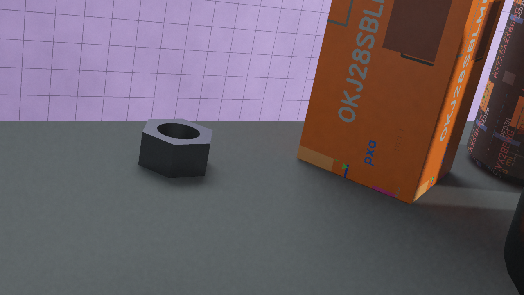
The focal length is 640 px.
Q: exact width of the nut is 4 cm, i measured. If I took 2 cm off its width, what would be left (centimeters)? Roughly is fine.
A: 2 cm.
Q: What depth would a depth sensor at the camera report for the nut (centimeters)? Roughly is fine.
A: 37 cm.
